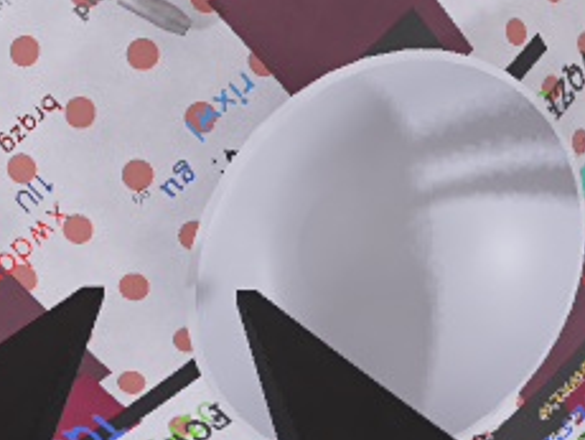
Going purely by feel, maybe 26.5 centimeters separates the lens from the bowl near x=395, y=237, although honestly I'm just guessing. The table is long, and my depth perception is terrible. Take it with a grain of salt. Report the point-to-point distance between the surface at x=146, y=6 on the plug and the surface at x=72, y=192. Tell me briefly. About 7.5 centimeters apart.
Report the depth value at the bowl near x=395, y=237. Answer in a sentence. I'd say 21.5 centimeters.
